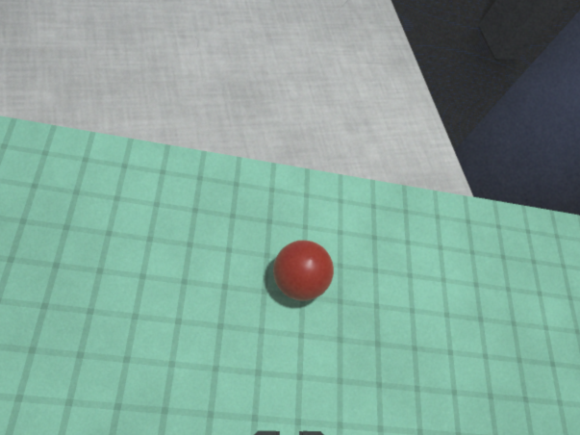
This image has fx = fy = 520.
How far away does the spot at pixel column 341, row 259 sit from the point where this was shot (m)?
0.407 meters
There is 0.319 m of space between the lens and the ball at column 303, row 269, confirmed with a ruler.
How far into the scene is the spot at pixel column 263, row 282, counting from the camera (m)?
0.349 meters
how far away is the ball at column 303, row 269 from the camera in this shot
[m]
0.319 meters
